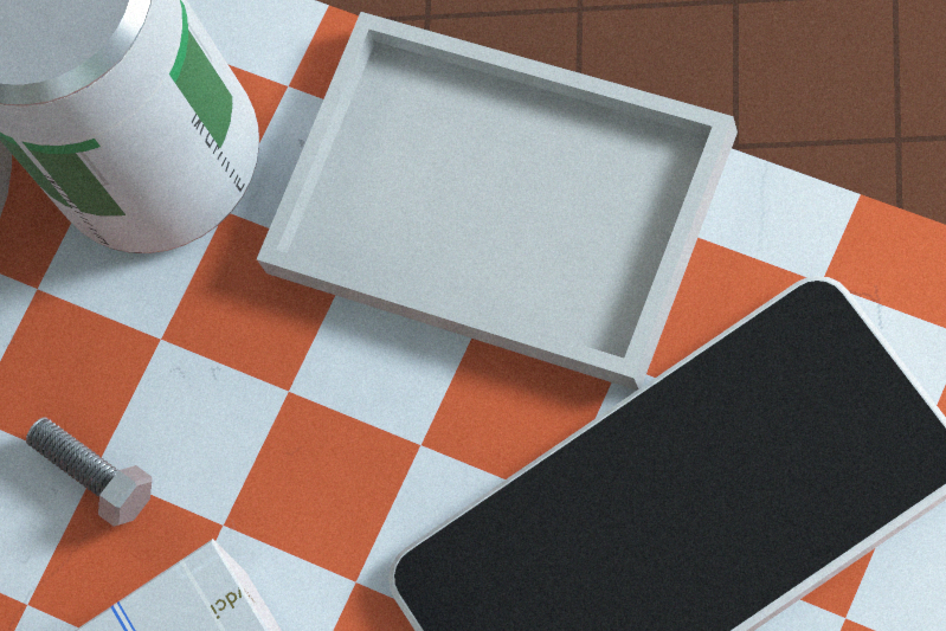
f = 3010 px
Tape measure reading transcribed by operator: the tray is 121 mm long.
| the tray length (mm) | 121 |
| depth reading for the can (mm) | 797 |
